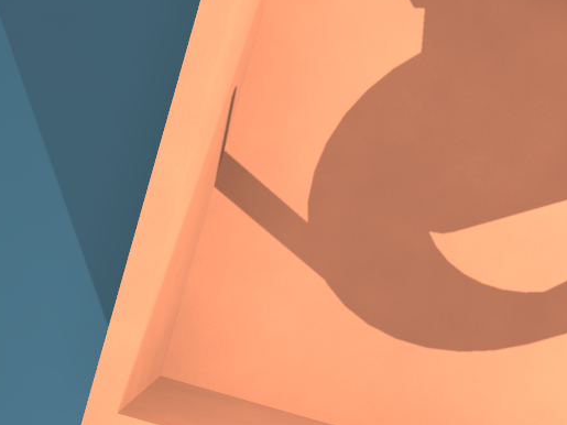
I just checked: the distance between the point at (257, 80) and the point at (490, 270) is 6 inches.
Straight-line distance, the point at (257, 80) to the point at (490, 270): 6 inches.
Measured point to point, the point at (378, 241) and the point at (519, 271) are 3 inches apart.
